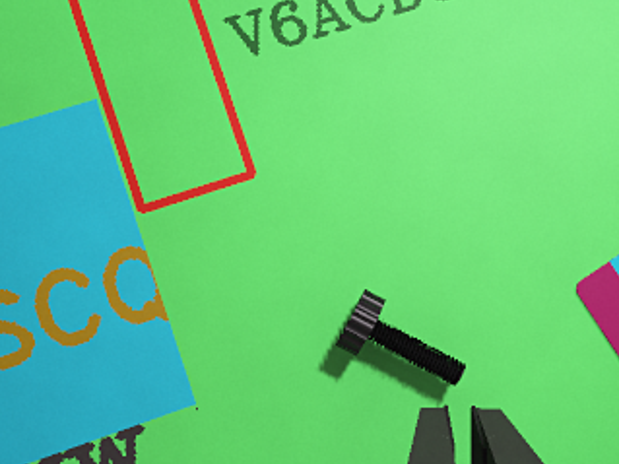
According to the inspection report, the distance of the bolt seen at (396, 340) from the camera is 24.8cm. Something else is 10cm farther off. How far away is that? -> 34.8cm
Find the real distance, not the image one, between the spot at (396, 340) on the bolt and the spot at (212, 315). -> ~5.8cm
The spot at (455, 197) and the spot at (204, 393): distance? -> ~10cm
